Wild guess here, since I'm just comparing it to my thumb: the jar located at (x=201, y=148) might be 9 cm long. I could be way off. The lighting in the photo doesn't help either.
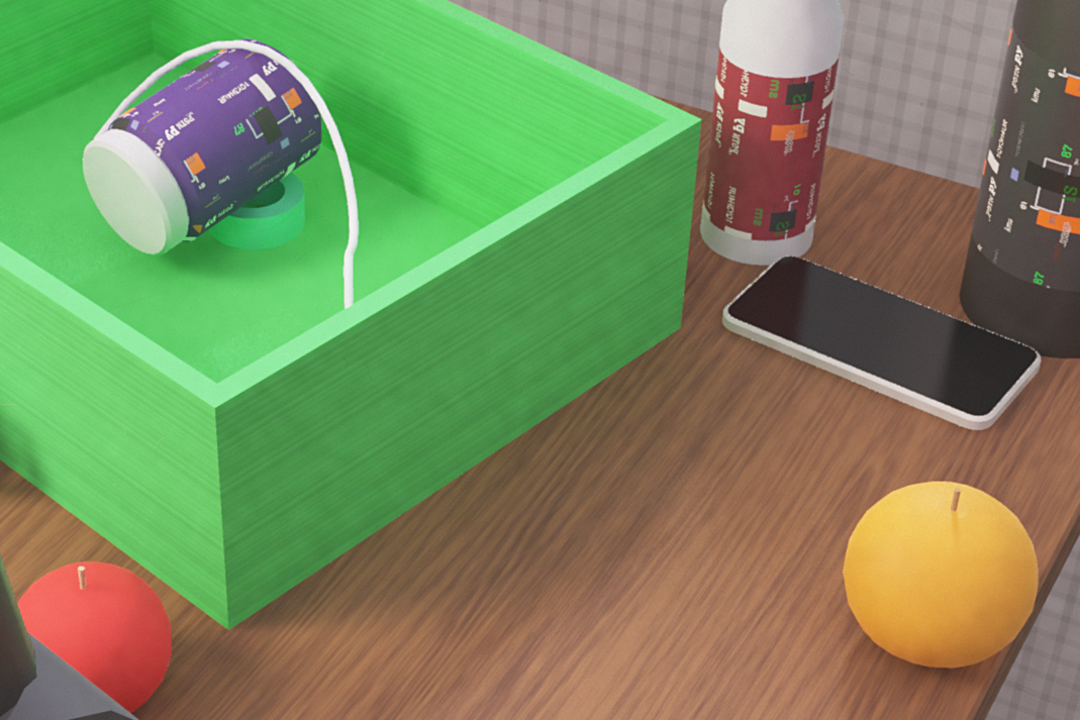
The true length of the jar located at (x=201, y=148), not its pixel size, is 12 cm.
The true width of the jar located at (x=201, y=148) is 7 cm.
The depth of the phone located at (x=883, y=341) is 107 cm.
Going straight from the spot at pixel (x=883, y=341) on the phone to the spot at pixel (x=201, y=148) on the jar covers 34 cm.
